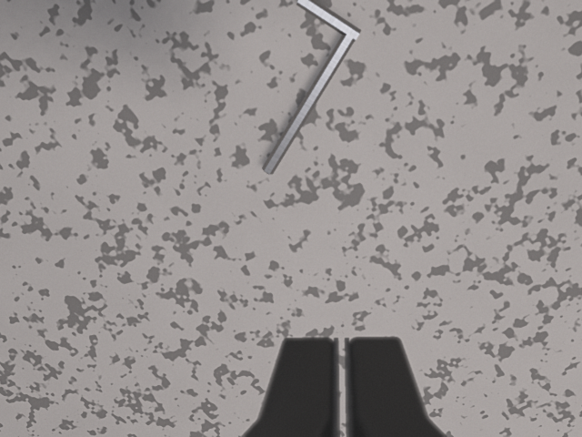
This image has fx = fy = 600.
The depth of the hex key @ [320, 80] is 17 centimetres.
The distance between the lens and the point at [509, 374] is 21 centimetres.
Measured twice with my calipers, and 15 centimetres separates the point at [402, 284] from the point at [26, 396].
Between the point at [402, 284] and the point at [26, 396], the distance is 15 centimetres.
